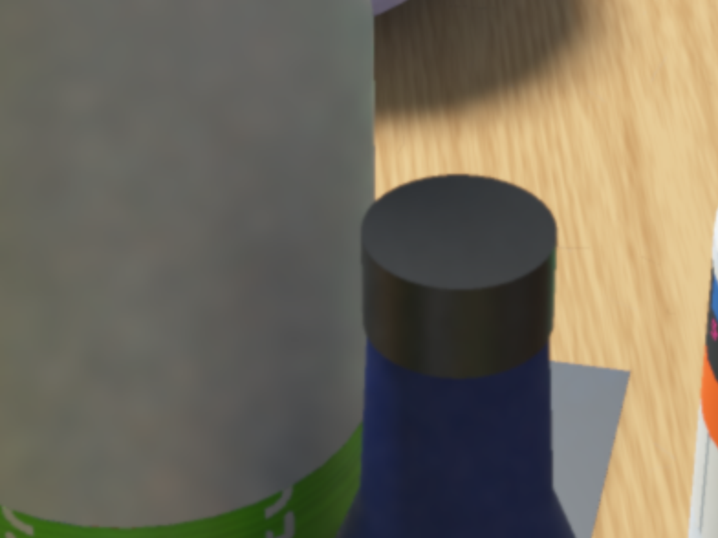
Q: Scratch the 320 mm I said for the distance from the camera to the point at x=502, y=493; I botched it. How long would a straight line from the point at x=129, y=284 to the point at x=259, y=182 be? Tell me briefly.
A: About 27 mm, straight-line.
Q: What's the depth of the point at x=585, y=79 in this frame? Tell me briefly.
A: 848 mm from the camera.
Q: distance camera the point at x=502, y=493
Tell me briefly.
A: Depth: 399 mm.
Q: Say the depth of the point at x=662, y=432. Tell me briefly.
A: I'd say 702 mm.
